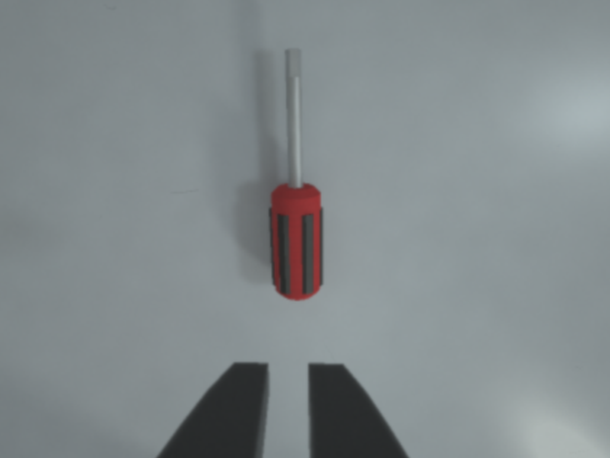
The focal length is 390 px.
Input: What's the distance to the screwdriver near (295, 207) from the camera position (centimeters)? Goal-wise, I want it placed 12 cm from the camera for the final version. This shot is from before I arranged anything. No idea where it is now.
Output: 16.4 cm
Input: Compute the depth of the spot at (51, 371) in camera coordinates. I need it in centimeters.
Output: 20.2 cm
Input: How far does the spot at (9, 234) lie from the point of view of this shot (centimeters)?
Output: 17.7 cm
